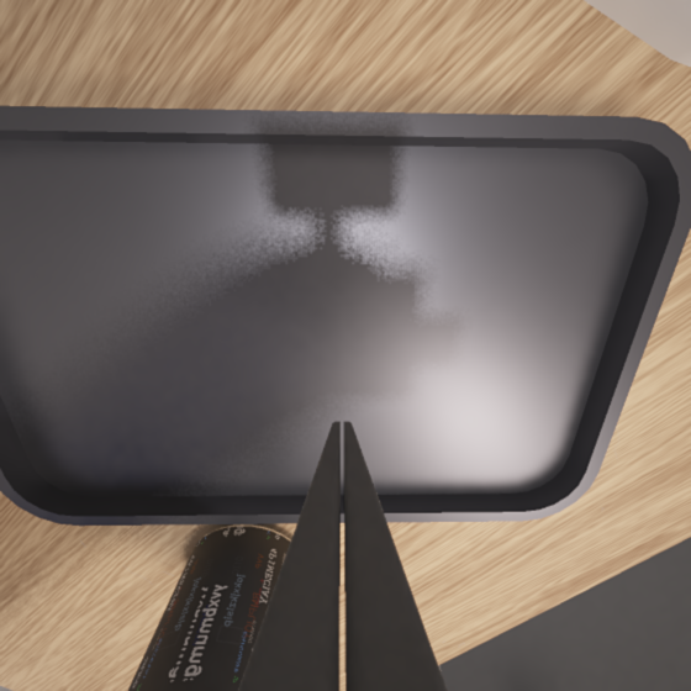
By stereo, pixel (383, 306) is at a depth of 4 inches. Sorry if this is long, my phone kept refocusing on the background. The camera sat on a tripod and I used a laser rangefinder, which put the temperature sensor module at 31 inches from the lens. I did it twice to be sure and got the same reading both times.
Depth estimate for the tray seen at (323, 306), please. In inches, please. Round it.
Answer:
4
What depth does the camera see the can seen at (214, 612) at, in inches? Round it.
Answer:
4
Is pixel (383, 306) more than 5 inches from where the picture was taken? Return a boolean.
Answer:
False
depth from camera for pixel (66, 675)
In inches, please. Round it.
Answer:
7
